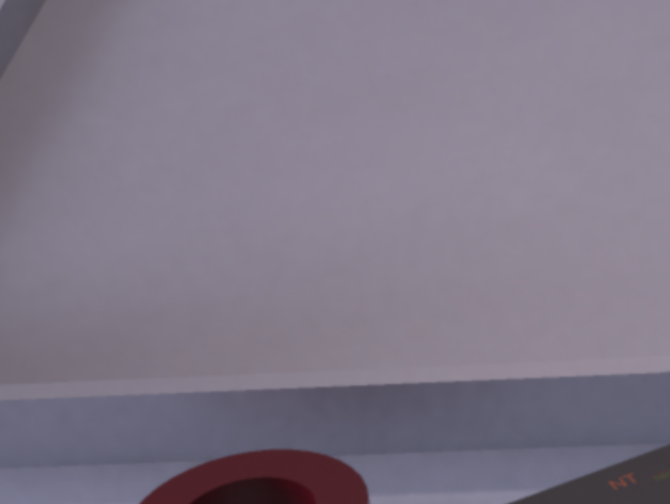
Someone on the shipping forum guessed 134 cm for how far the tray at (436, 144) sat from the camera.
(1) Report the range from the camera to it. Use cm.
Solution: 123.9
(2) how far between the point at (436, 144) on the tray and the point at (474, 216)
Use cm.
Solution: 4.4
